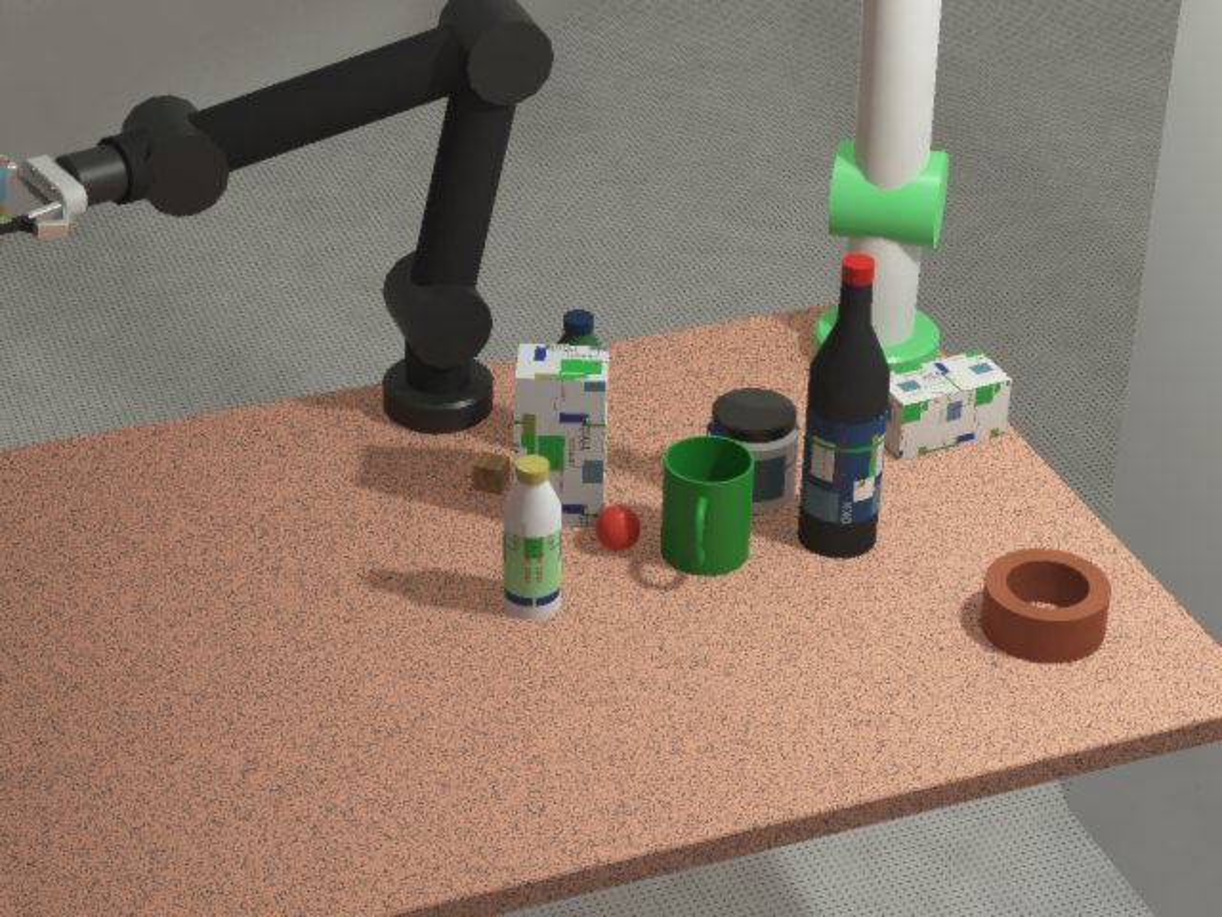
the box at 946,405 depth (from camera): 2.83 m
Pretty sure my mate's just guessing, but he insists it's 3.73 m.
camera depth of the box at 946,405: 2.83 m
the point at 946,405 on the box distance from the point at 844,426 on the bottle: 0.25 m
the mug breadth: 0.08 m
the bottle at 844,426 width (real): 0.07 m
